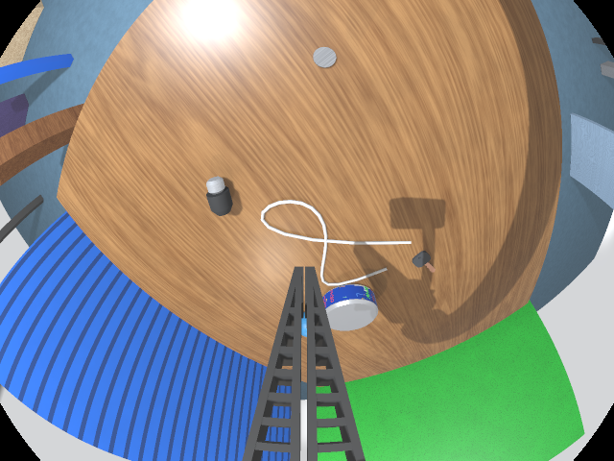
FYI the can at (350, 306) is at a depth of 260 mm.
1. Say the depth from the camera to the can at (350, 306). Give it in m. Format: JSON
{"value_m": 0.26}
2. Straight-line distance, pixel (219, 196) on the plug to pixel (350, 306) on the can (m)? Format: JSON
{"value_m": 0.199}
